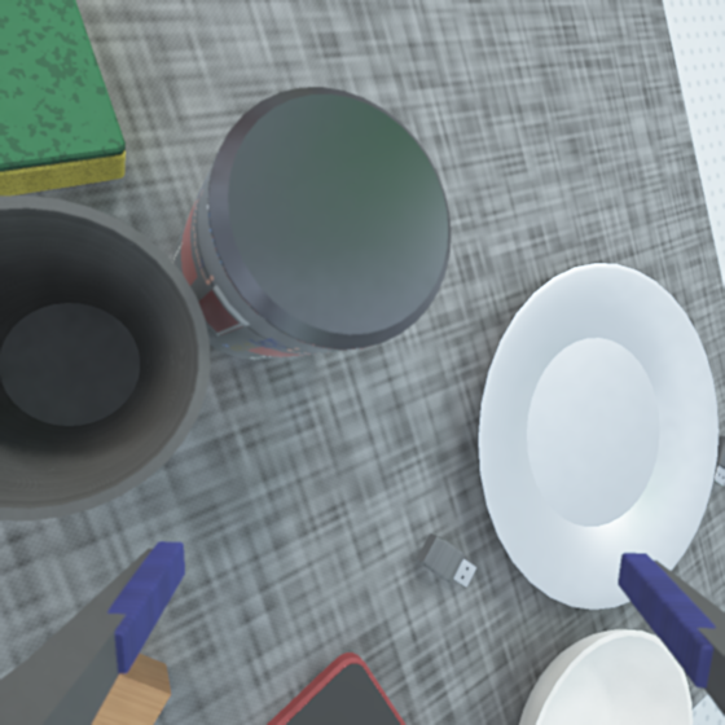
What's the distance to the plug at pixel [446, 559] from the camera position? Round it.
Depth: 11 in.
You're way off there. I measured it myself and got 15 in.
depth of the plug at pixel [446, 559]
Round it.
Depth: 15 in.
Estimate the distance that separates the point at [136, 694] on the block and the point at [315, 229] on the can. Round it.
Straight line: 10 in.
